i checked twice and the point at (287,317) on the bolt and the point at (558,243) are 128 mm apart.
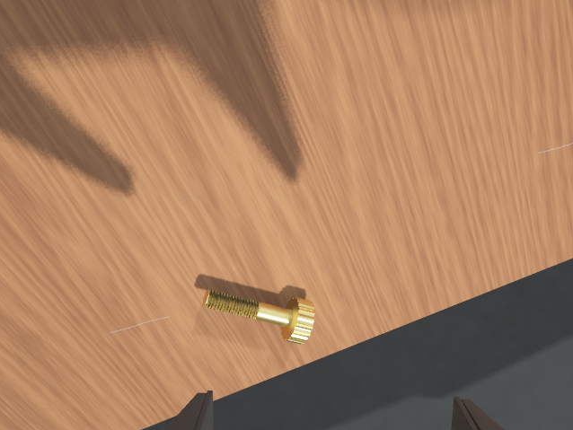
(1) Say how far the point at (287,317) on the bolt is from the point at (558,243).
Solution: 128 mm
